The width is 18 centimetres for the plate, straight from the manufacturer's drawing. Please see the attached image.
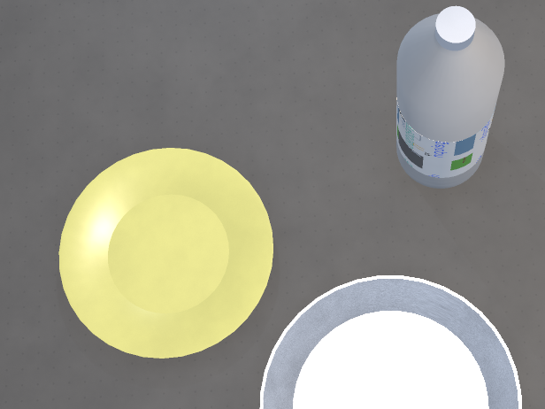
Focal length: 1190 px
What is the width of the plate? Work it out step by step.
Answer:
Real size ≈ 18.0 cm (from the question)
No estimate is needed, so the answer is 18.0 cm.
